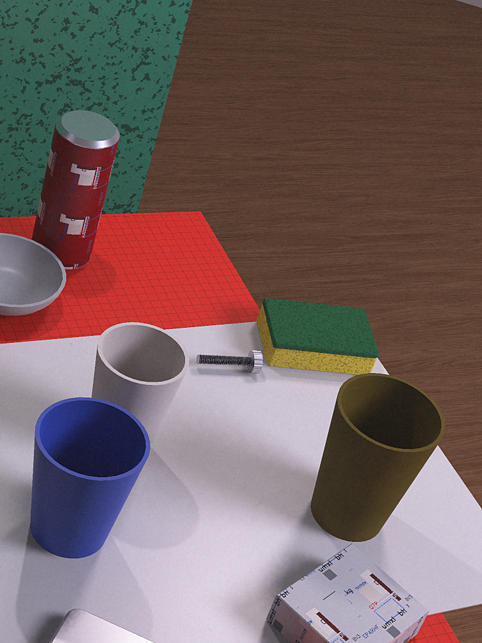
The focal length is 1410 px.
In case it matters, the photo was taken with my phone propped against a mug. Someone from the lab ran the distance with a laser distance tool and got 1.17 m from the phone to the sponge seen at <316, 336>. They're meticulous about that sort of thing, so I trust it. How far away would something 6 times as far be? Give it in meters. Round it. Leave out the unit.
7.02
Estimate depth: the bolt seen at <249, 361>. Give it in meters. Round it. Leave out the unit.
1.15
